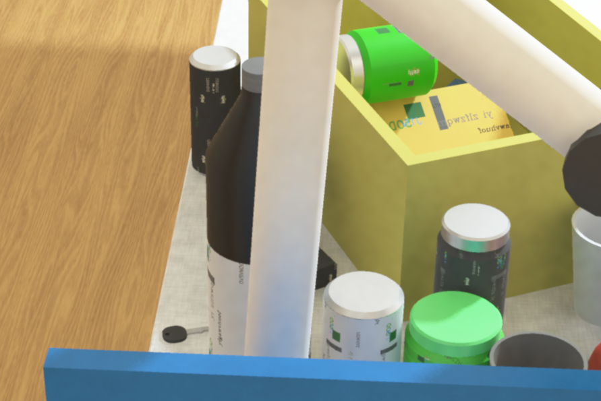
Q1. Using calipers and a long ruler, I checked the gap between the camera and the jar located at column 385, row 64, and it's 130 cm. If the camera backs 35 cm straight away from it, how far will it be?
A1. That comes to 165 cm.

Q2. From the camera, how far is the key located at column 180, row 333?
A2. The camera sees the key located at column 180, row 333 at a depth of 120.8 cm.

